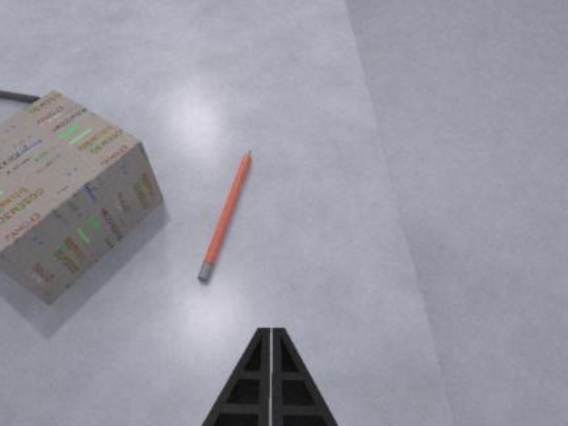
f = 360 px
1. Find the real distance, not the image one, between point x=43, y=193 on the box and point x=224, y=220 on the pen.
Just about 13.9 cm.
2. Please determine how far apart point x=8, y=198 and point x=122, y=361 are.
I get 14 cm.
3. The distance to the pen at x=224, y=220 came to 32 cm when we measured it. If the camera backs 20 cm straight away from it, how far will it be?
That comes to 52 cm.
